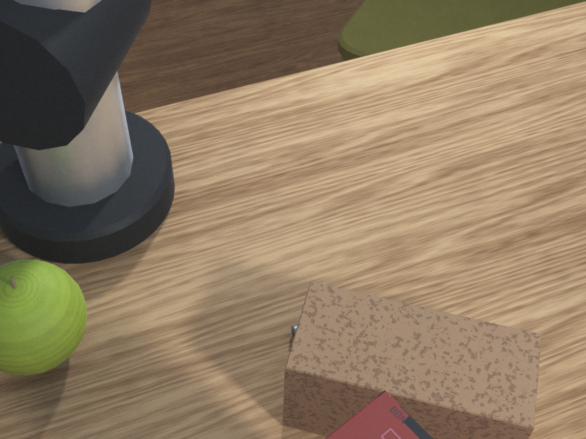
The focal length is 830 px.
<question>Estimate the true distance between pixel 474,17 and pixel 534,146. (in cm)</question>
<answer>It comes to 75.3 cm.</answer>
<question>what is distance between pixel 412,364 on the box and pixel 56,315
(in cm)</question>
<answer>That's roughly 21.9 cm.</answer>
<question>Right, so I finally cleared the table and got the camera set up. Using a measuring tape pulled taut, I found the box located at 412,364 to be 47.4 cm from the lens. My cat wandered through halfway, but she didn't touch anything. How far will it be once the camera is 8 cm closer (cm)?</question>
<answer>It works out to 39.4 cm.</answer>
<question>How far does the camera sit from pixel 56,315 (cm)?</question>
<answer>It's 51.2 cm away.</answer>
